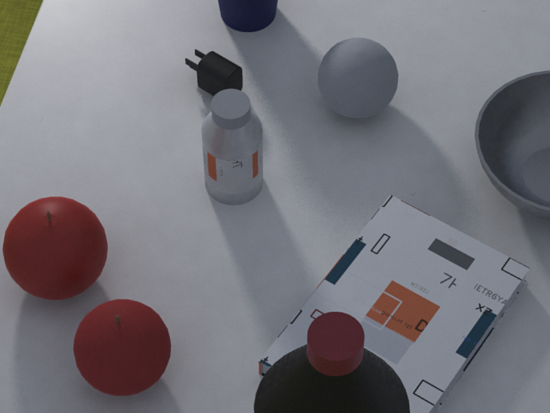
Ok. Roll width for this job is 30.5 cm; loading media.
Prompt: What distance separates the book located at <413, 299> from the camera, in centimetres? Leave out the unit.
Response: 116.1

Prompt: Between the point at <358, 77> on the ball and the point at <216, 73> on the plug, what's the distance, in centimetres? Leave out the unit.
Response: 12.2

